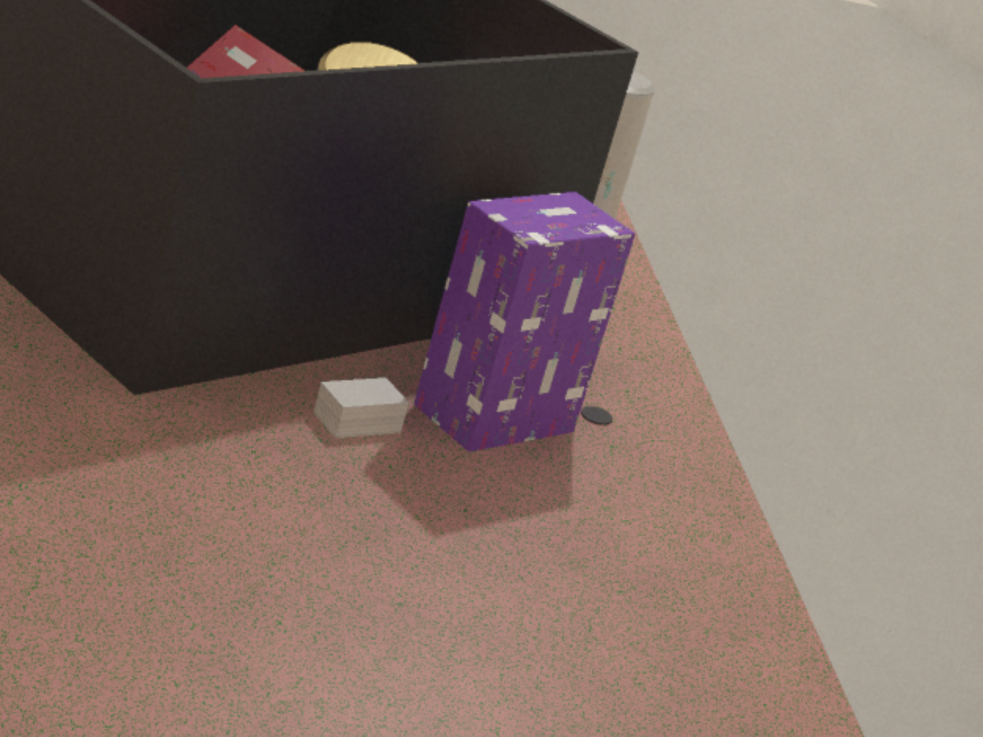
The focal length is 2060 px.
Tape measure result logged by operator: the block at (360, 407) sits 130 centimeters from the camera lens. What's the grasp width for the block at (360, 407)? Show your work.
Distance ≈ 130.0 cm (given)
Edge pixels: (359, 381), (362, 434)
Size in pixels = √((362 − 359)² + (434 − 381)²) = 53 px
Real size = distance × size in pixels / focal length = 130.0 × 53 / 2060 = 3.3 cm
